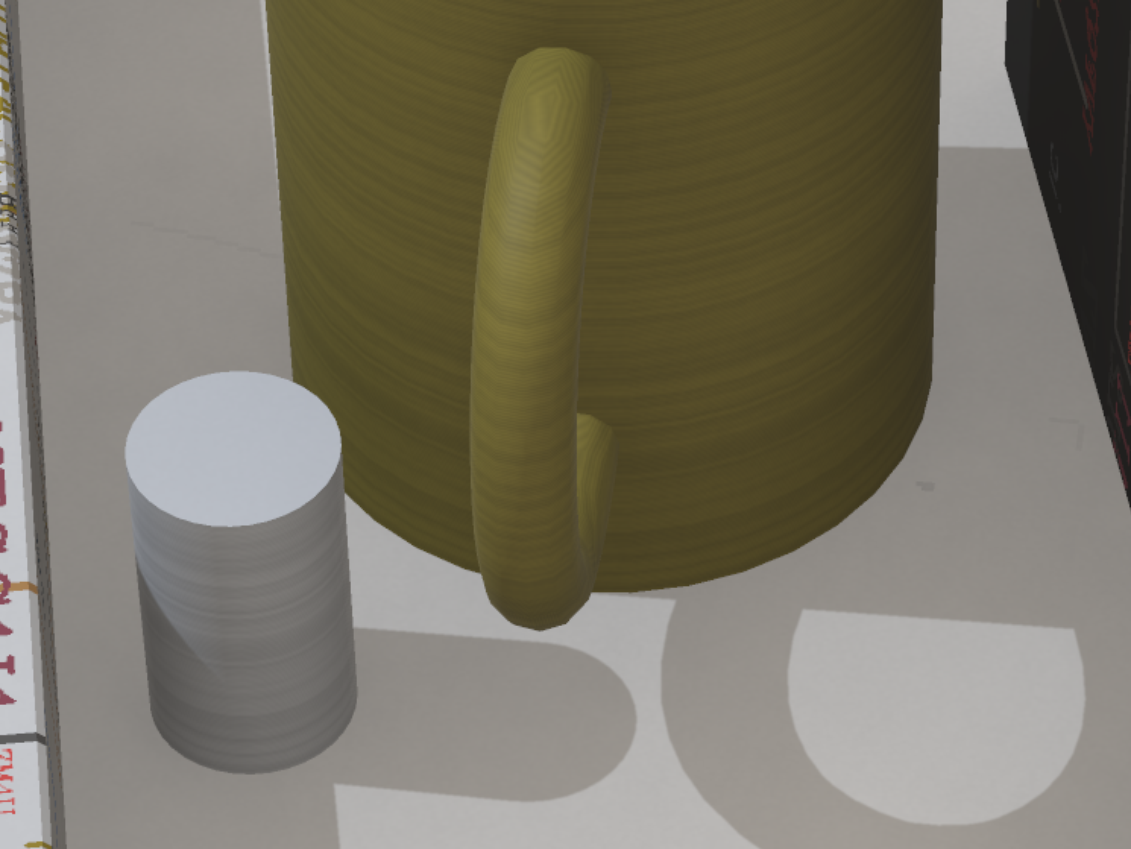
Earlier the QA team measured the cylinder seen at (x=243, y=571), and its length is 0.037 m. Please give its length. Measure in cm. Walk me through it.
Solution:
True size = 3.7 cm (your figure)
So the length is 3.7 cm.
